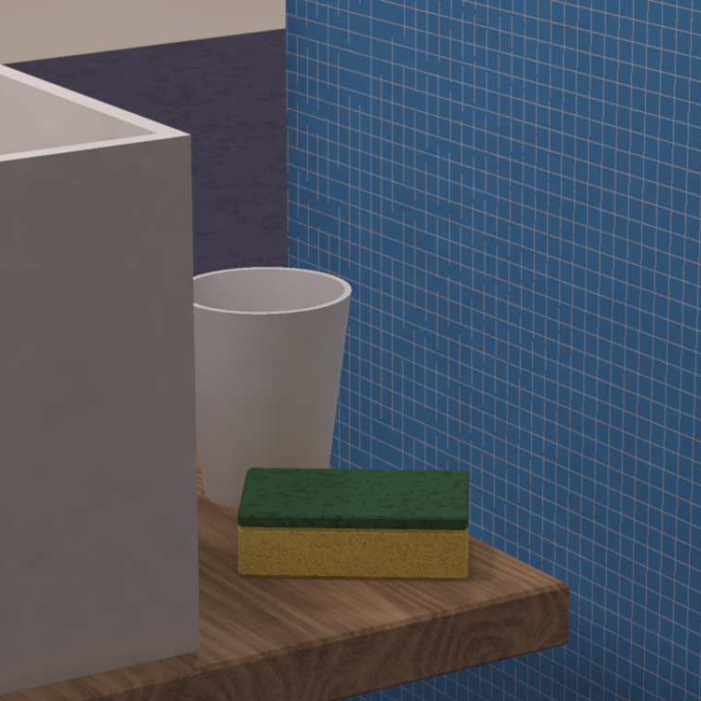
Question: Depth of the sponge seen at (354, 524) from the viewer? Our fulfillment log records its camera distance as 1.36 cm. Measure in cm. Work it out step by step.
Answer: 1.36 cm can't be right, so I'll go by the picture.
Real size ≈ 10.1 cm
Opposite edges: (238, 522), (467, 525)
Apparent size = √((467 - 238)² + (525 - 522)²) = 229 px
Focal length ≈ 3080 px
Depth = focal length × real size / apparent size = 3080 × 10.1 / 229 = 135.8 cm
